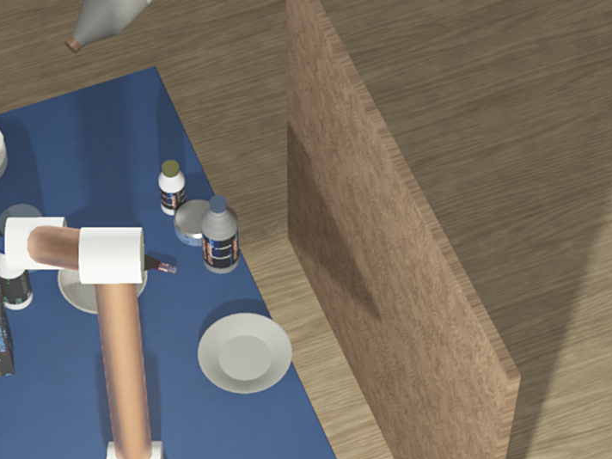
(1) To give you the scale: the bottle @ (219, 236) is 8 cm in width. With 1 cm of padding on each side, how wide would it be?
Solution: 10 cm
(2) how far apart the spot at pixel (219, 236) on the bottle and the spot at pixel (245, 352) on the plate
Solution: 26 cm
